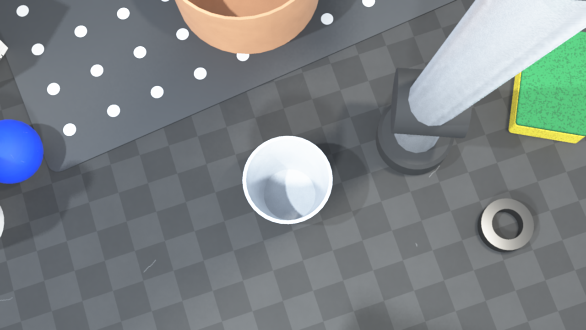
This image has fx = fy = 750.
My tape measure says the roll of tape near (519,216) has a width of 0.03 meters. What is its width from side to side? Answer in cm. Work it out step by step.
Real size ~ 3.0 cm (your figure)
So the width is 3.0 cm.
